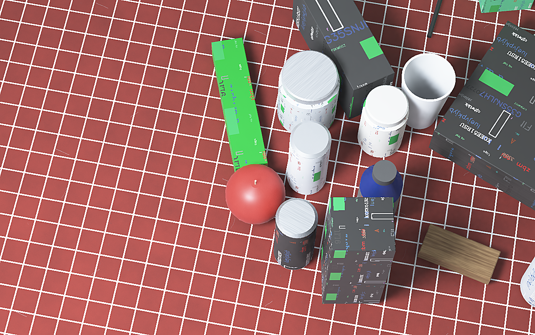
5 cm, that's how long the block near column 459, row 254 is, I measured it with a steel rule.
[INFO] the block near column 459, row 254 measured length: 5 cm
